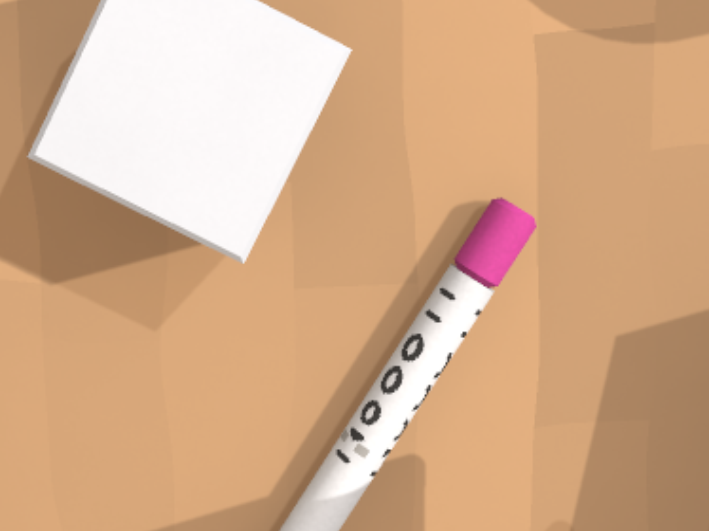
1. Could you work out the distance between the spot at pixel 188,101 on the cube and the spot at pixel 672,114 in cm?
7.9 cm.
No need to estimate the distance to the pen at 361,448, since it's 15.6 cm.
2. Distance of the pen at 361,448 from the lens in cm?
15.6 cm.
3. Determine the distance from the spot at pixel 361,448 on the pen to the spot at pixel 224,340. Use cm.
2.8 cm.
